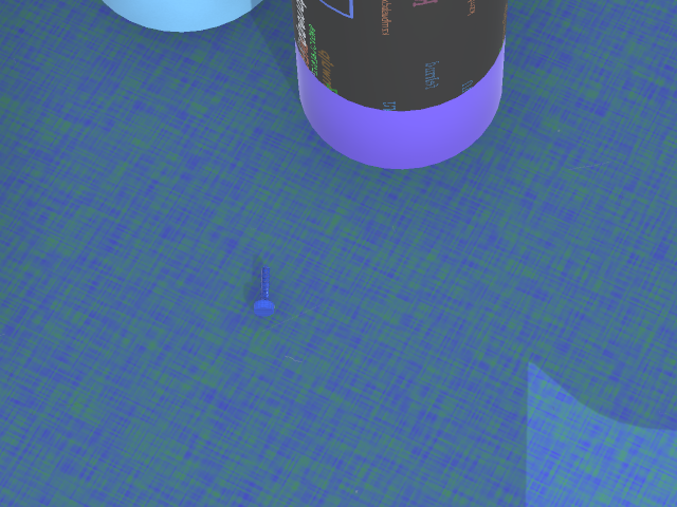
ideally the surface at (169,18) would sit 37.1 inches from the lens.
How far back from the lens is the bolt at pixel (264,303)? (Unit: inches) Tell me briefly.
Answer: 31.4 inches or so.
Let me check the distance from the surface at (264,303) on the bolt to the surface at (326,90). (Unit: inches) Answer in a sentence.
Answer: I get 3.1 inches.
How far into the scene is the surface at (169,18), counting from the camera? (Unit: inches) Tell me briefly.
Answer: 33.3 inches, roughly.
